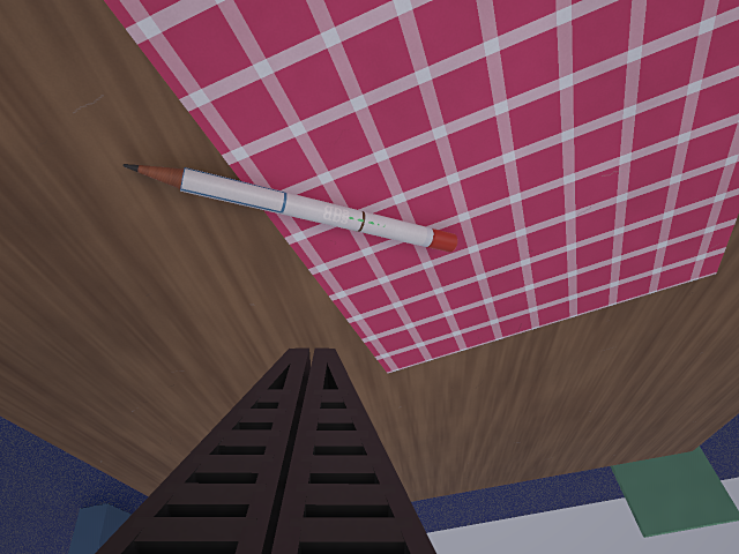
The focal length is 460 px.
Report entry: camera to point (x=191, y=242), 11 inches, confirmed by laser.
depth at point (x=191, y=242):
11 inches
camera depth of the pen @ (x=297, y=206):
10 inches
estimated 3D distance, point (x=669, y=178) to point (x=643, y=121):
2.2 inches
